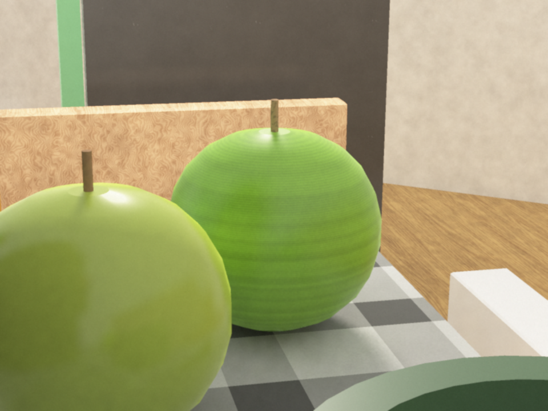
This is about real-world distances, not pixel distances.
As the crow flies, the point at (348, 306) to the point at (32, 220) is 143 mm.
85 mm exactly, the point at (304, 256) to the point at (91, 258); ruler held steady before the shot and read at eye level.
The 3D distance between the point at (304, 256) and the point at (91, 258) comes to 85 mm.
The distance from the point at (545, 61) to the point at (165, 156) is 2339 mm.
